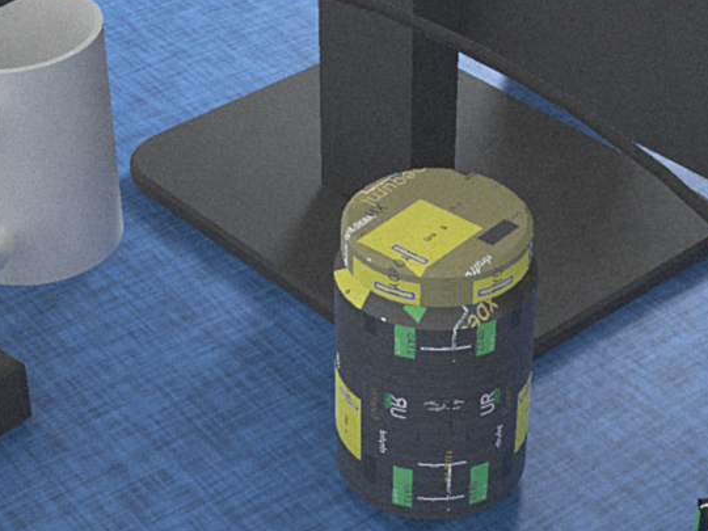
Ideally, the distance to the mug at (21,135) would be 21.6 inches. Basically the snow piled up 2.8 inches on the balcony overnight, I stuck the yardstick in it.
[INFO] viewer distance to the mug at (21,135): 26.5 inches.
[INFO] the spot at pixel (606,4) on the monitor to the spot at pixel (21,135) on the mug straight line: 8.9 inches.
